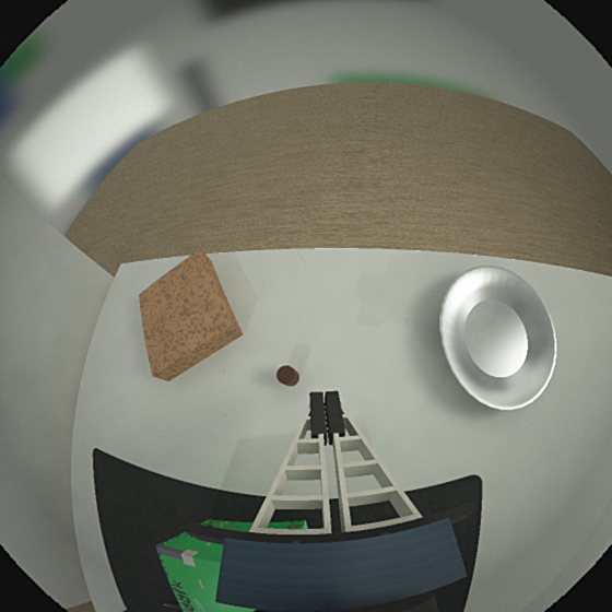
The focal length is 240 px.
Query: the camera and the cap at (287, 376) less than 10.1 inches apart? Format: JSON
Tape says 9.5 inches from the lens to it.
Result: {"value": true}
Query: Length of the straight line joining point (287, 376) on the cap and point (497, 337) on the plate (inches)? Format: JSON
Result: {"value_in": 10}
